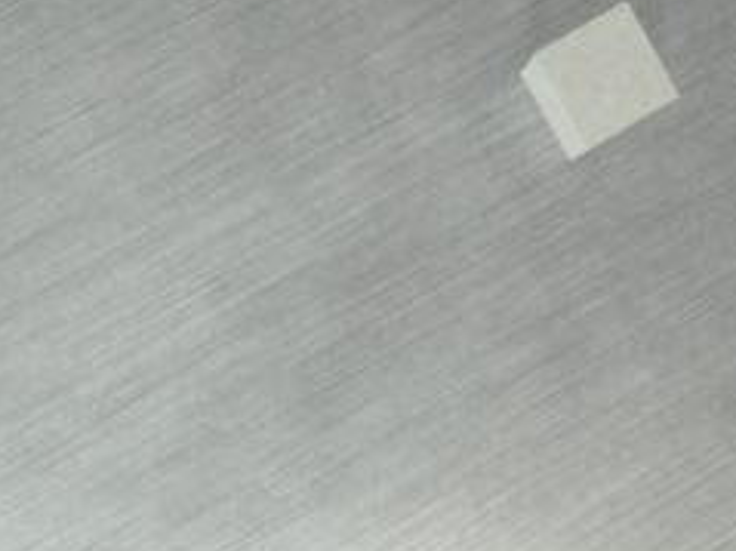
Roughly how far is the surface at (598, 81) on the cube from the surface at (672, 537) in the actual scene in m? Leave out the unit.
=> 0.139
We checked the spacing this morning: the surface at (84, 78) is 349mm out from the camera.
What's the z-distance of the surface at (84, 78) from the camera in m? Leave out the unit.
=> 0.349
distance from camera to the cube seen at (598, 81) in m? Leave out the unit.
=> 0.315
